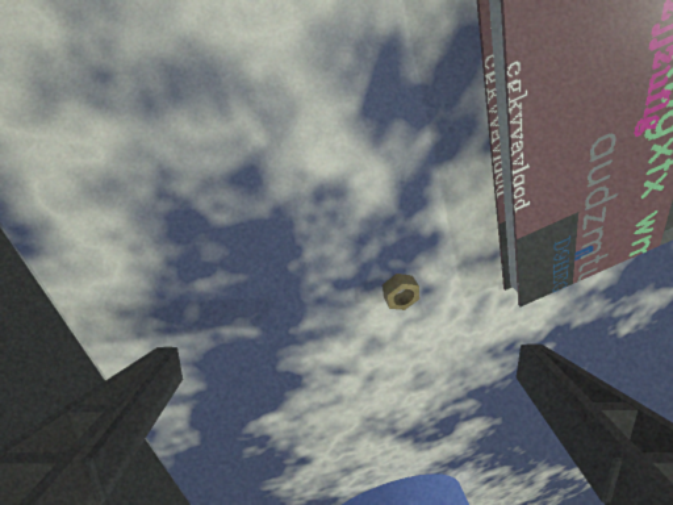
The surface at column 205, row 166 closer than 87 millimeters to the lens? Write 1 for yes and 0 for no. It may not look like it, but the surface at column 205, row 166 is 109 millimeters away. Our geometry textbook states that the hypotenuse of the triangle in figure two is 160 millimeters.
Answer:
0
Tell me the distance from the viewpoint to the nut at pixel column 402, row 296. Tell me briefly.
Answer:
158 millimeters.
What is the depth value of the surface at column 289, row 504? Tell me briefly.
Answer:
The depth is 255 millimeters.
